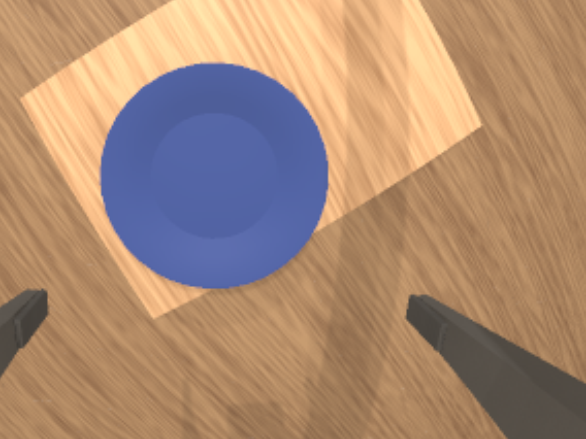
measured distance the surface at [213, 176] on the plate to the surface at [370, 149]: 5.8 inches
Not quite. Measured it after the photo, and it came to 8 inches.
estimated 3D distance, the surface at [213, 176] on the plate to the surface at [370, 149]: 8 inches
